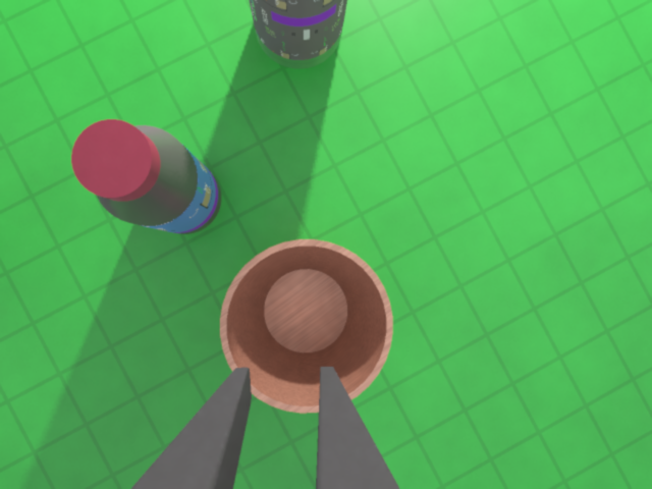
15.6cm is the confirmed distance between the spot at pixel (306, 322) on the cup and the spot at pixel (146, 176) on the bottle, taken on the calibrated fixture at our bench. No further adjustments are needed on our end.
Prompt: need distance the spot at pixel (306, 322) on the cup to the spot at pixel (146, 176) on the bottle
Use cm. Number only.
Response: 15.6

